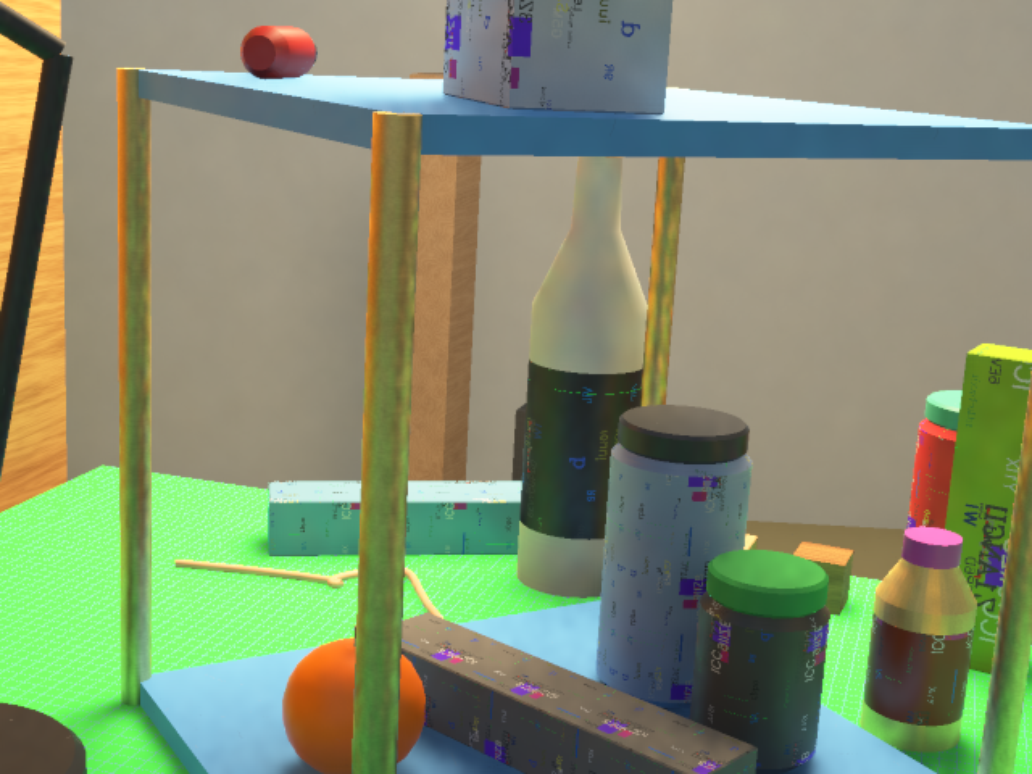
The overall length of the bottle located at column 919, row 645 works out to 0.118m.
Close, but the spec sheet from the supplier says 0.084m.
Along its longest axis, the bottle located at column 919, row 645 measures 0.084m.
